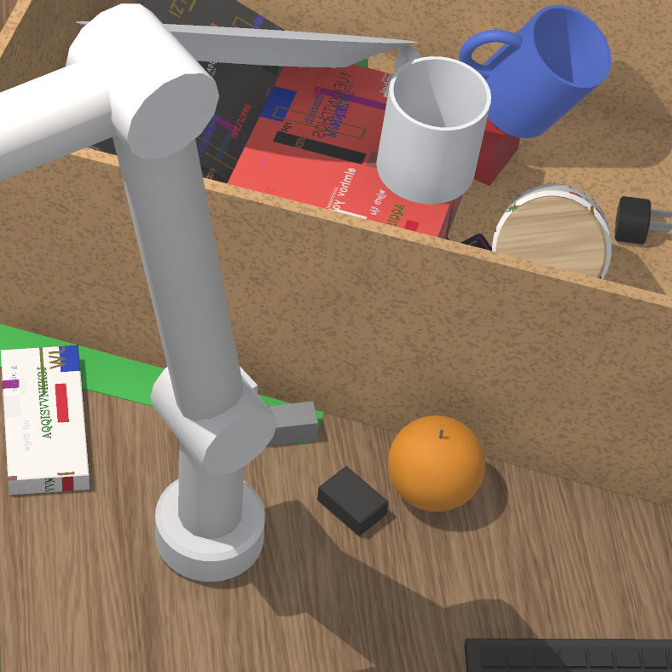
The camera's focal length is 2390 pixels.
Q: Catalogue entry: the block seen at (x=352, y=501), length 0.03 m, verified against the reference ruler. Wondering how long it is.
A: 0.03 m
